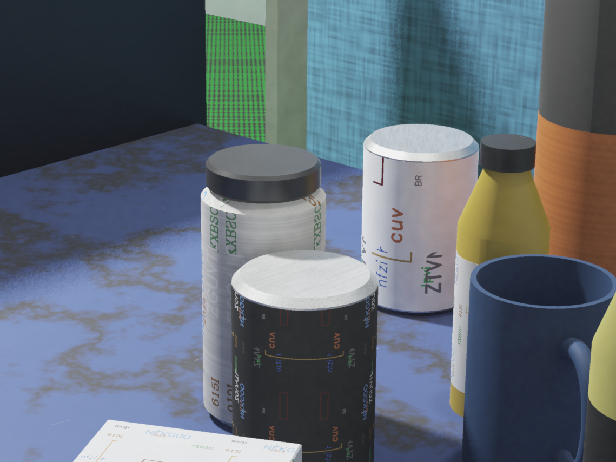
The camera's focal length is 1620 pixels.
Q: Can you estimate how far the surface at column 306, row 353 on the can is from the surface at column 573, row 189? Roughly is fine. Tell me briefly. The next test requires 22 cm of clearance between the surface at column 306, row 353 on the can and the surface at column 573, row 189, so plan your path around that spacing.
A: Around 21 cm, point to point.
